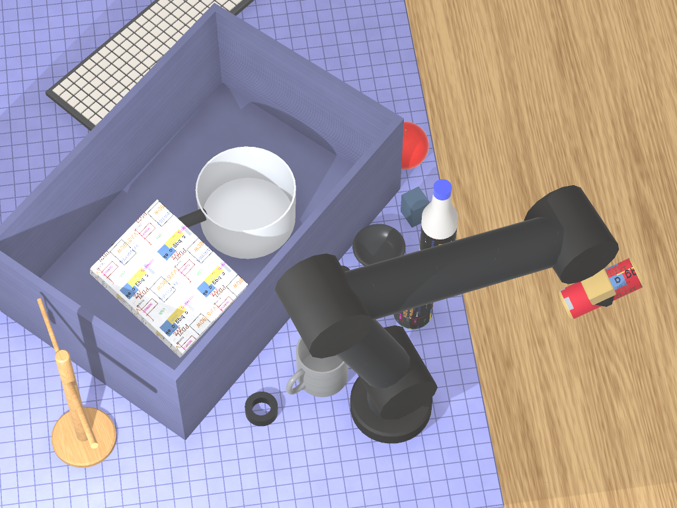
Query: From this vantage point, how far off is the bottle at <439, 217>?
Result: 3.2 m.
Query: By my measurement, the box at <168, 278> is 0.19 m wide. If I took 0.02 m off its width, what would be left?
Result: 0.17 m.
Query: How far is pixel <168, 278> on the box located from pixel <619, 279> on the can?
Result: 0.69 m.
